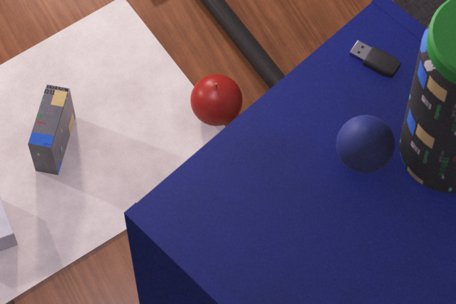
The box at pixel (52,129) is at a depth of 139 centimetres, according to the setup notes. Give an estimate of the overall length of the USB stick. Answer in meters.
It's 0.031 m long.
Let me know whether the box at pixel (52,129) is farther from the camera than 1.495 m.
no
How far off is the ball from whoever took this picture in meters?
0.795 m from the camera.
